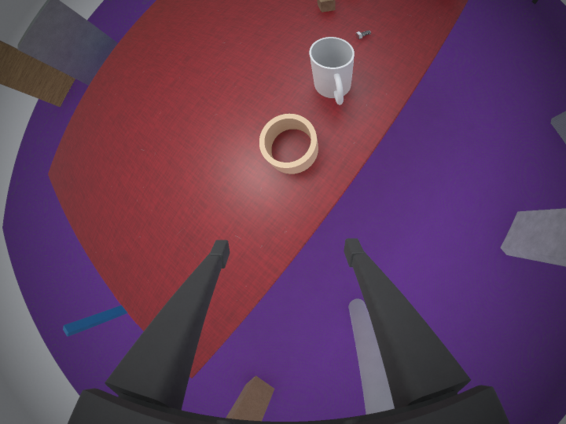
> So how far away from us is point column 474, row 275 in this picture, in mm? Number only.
1017
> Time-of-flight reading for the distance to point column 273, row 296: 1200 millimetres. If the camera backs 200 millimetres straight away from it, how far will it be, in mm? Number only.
1400
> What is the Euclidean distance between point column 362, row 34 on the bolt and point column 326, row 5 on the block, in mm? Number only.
114
